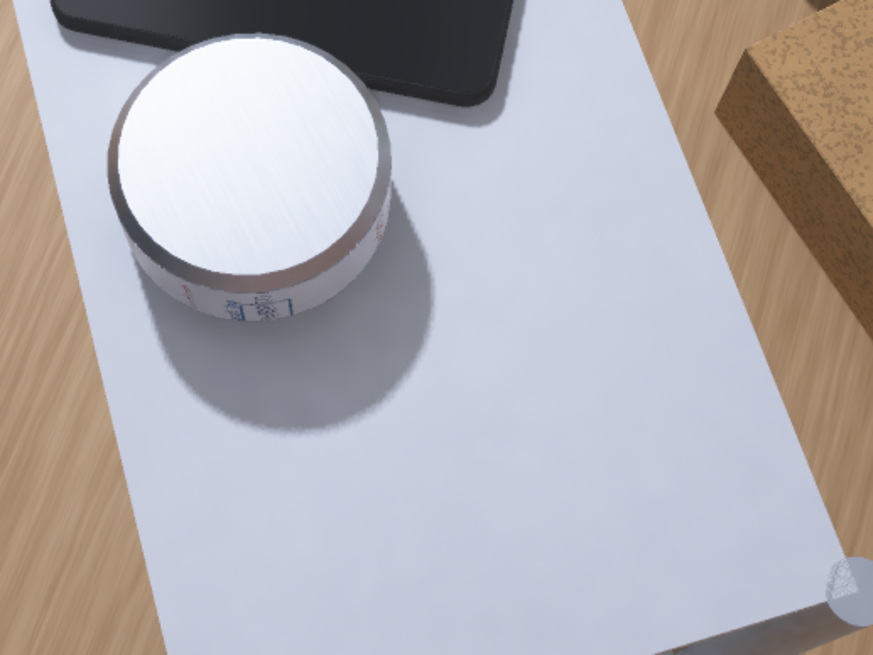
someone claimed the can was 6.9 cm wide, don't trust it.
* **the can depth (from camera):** 44.4 cm.
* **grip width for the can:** 8.3 cm.
